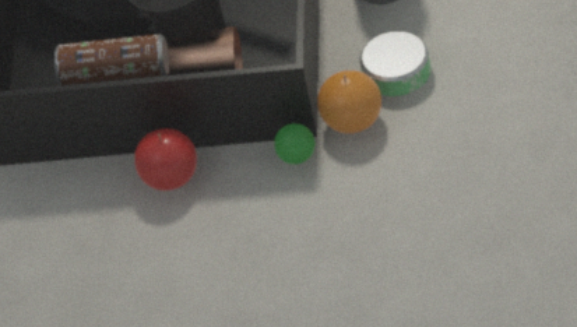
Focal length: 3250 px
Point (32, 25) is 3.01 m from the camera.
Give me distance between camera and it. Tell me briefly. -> No need to estimate: it's 3.01 m.
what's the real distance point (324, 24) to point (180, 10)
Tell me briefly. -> I get 0.16 m.
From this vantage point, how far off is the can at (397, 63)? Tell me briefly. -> Depth: 2.87 m.
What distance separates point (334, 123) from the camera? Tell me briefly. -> That's 2.83 m.
